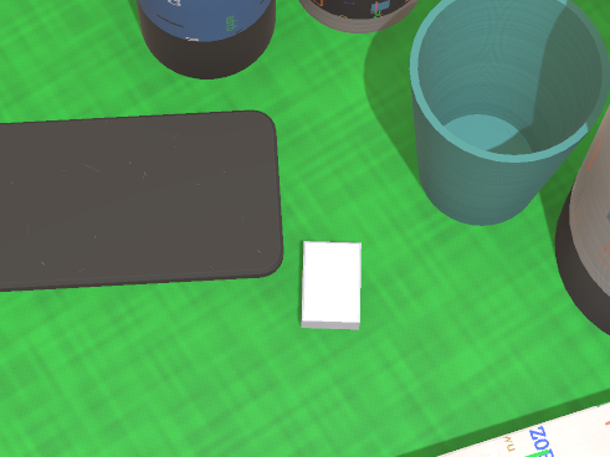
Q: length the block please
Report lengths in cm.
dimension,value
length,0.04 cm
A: That 0.04 cm doesn't fit this picture. I'd estimate 3.5 cm.
